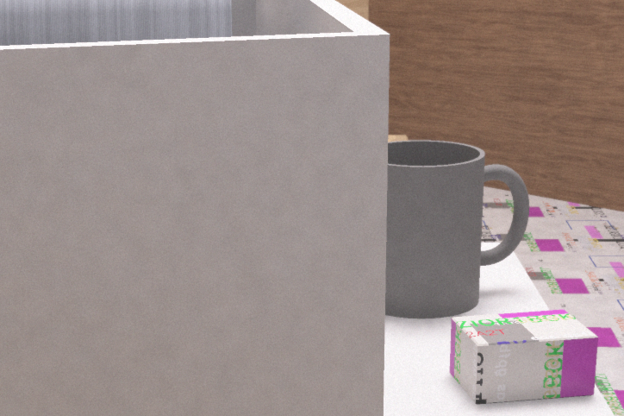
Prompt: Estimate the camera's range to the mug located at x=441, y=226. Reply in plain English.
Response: It's 28.9 inches away.

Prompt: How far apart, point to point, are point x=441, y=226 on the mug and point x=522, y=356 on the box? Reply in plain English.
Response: Straight line: 5.3 inches.

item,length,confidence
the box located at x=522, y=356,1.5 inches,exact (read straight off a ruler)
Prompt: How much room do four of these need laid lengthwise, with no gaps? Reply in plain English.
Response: It works out to 6 inches.

